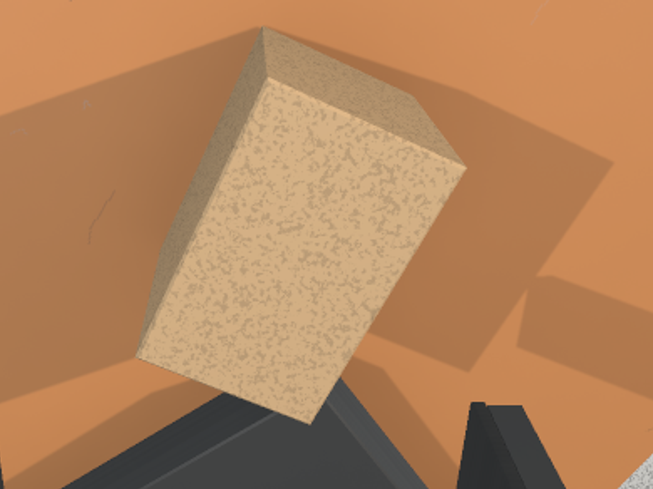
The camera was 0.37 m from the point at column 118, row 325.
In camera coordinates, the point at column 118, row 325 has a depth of 0.37 m.
